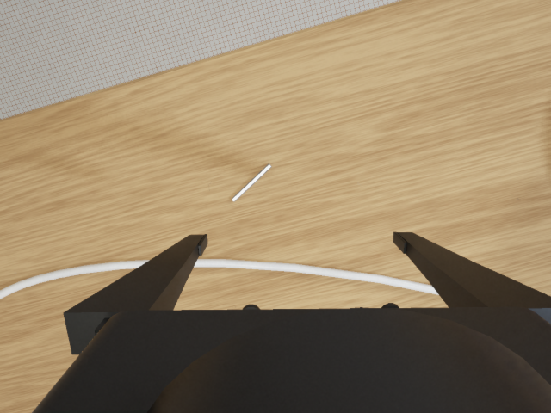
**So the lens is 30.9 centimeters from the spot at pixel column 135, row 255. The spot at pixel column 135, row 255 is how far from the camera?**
30.9 centimeters

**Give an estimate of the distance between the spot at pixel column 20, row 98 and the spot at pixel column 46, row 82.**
~11.6 centimeters

